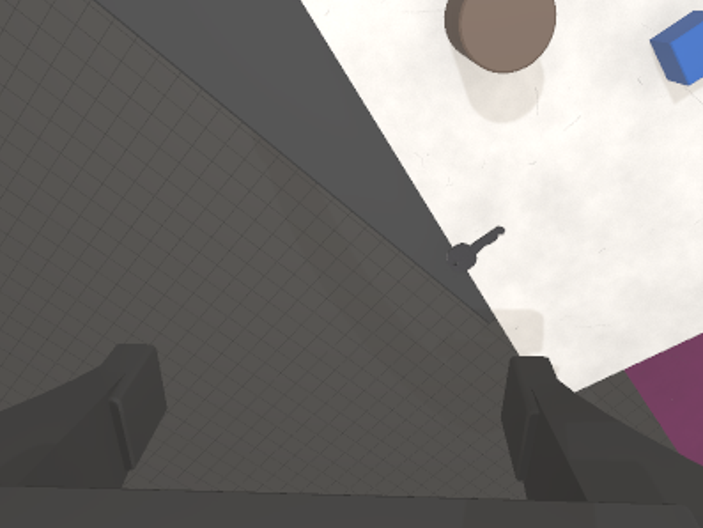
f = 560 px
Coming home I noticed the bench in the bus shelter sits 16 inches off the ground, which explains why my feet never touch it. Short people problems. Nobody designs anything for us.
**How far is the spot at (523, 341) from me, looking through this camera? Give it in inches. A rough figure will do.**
Looks like 17 inches.

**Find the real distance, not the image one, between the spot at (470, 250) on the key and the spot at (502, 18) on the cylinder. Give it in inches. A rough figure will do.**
Around 7 inches.

